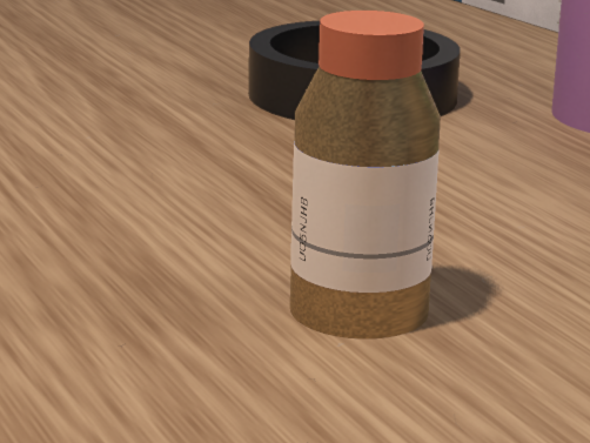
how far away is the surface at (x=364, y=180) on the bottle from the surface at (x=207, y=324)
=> roughly 67 millimetres
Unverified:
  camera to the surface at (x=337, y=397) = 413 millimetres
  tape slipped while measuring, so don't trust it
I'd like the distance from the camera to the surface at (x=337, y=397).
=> About 420 millimetres.
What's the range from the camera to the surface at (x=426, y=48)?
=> Somewhere near 705 millimetres.
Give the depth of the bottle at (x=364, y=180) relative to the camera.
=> Looks like 438 millimetres.
